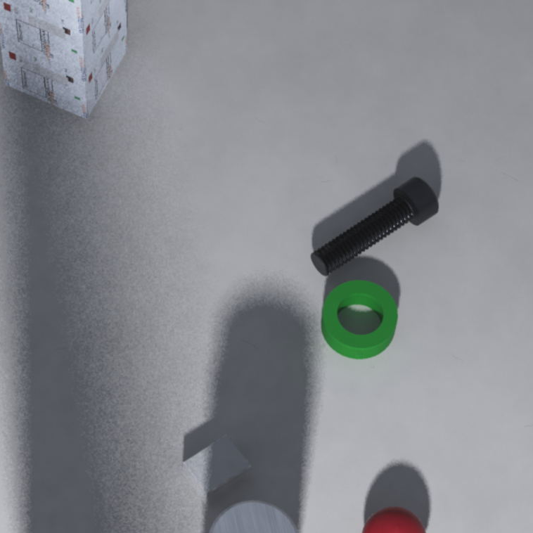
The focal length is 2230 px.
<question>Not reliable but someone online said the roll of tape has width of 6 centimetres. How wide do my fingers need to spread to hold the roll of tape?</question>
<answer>5 centimetres</answer>
